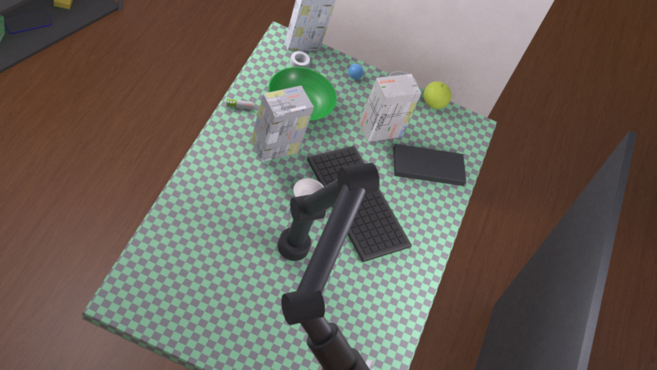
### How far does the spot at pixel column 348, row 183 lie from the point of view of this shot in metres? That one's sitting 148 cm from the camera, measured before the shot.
1.48

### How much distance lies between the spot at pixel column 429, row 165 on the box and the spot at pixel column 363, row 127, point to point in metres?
0.17

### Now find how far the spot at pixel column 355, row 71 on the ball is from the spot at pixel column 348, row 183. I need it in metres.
0.71

